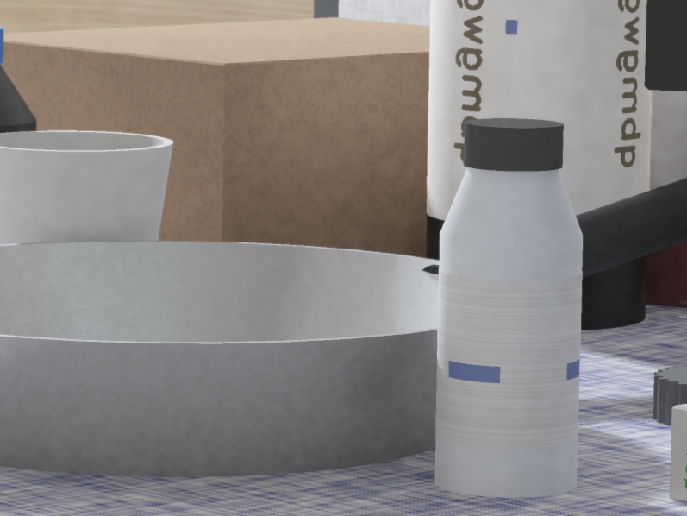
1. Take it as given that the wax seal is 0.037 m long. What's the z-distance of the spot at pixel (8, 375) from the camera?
around 1.144 m
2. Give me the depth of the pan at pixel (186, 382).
around 1.136 m
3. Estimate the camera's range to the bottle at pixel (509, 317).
around 1.126 m
